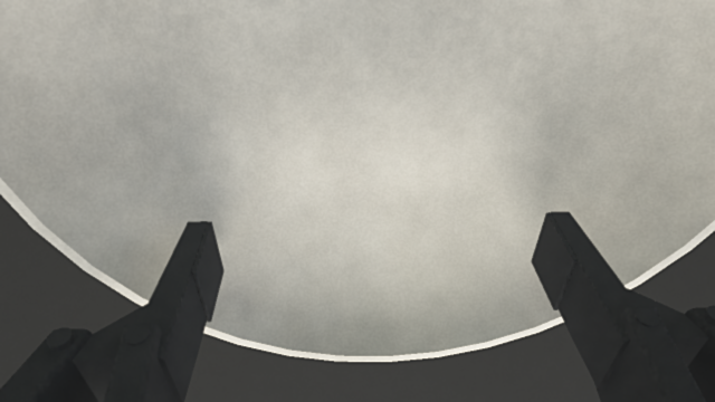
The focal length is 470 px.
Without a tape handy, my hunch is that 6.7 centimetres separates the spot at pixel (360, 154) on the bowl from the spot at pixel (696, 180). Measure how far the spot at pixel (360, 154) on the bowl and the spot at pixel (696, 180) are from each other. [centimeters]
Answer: 9.1 centimetres
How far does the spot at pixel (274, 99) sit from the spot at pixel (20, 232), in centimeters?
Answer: 10.8 centimetres
